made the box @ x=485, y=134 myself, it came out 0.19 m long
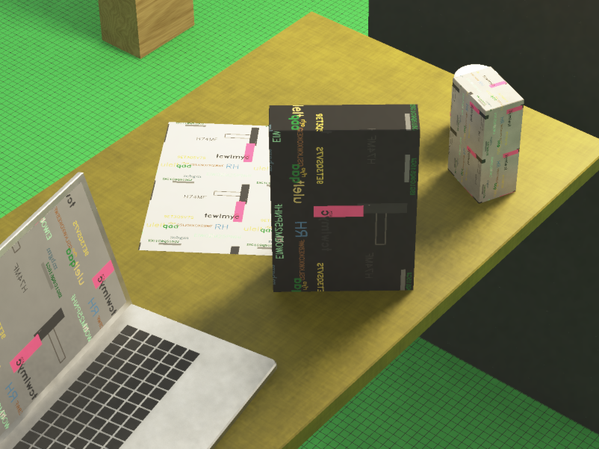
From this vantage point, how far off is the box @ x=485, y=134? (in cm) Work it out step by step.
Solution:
Real span = 19.0 cm (your figure)
Edges: (481, 202), (489, 67)
Span in the image = √((489 - 481)² + (202 - 67)²) = 135 px
Focal length ≈ 1620 px
Distance from the camera = focal length · real span / span in the image = 1620 · 19.0 / 135 = 228.0 cm
